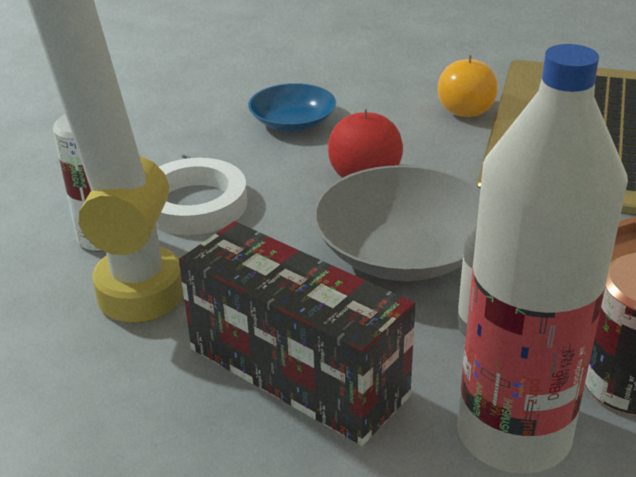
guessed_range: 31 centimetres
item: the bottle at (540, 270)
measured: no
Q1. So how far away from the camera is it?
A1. 57.1 centimetres

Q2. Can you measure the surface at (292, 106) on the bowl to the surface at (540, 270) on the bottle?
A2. 62.4 centimetres

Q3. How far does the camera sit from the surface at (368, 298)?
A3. 69.1 centimetres

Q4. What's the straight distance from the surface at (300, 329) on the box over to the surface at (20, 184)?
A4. 48 centimetres

